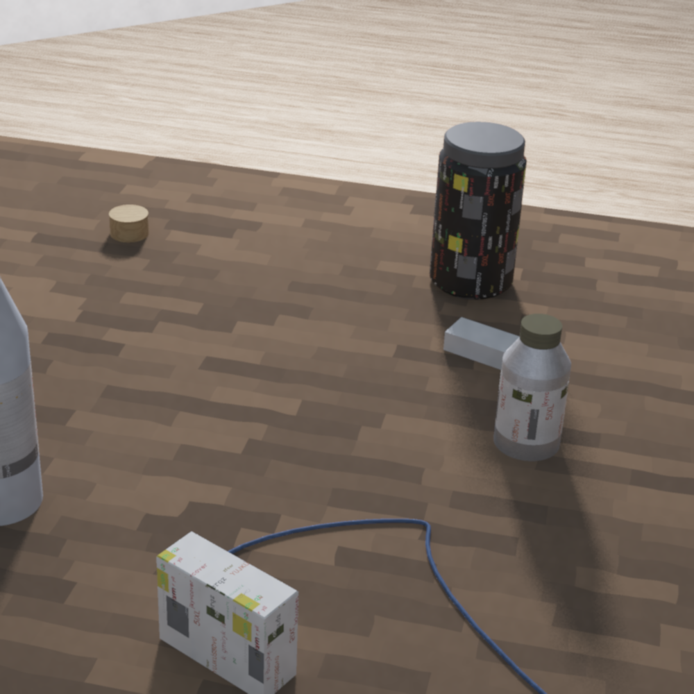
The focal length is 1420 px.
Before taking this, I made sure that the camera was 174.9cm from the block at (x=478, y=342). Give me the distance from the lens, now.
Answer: That's 174.9cm.
